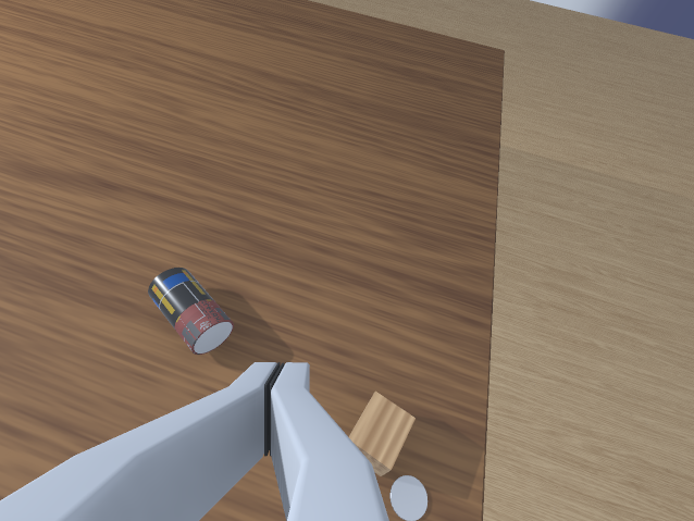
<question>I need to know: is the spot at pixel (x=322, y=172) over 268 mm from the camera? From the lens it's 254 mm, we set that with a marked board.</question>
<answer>No.</answer>
